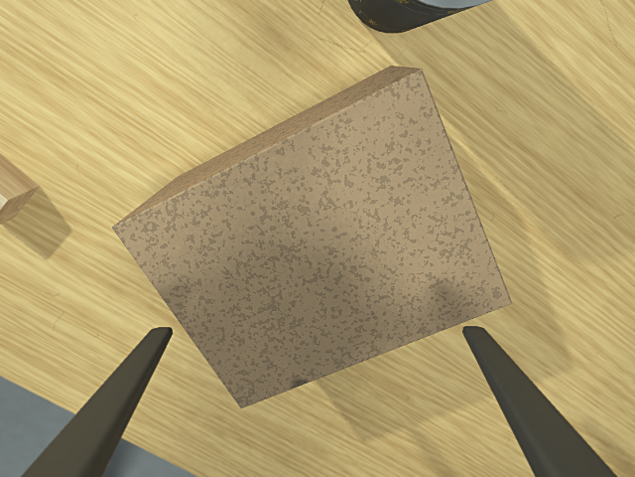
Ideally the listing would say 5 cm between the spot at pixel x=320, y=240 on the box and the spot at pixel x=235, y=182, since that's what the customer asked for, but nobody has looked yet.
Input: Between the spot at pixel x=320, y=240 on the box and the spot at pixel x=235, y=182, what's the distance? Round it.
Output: Around 4 cm.
